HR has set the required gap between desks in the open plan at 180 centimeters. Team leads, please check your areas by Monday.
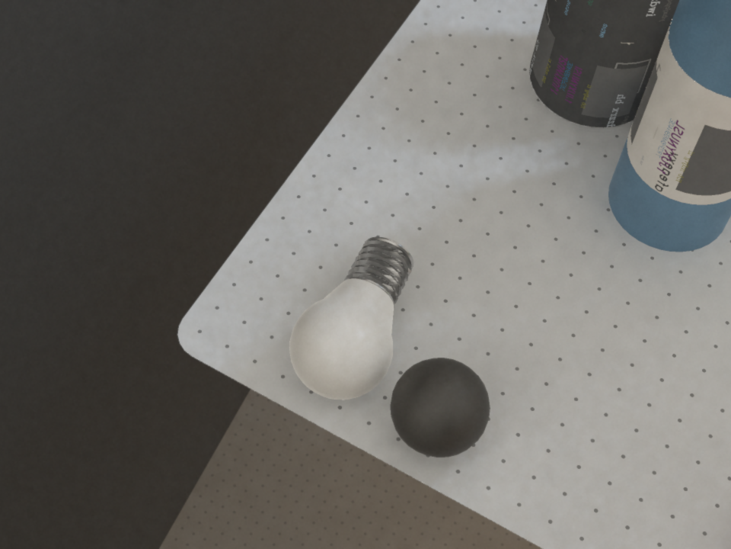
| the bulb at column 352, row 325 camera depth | 58.1 centimeters |
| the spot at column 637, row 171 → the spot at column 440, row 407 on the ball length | 15.8 centimeters |
